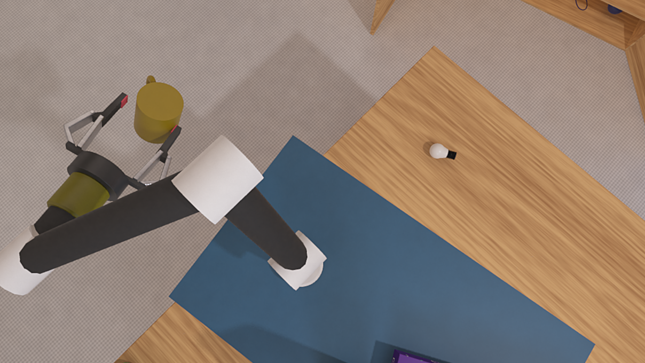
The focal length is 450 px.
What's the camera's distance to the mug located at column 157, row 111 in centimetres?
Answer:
69.1
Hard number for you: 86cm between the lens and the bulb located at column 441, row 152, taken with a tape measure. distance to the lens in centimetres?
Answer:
86
